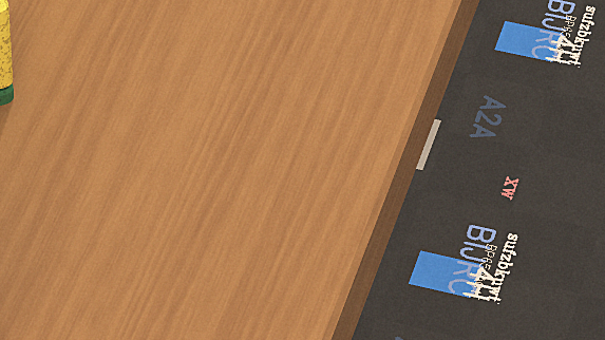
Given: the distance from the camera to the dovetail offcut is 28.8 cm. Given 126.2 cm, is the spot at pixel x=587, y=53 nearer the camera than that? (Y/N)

N

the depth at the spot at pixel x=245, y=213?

Maybe 95.9 cm.

